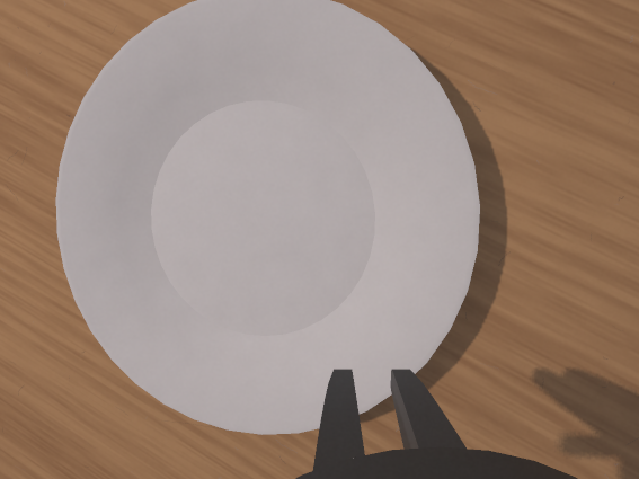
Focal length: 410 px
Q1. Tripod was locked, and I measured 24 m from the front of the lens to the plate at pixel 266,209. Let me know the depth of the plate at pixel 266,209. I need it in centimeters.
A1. I think there's been a mix-up: it looks like 23.8 centimeters, not 24 m.

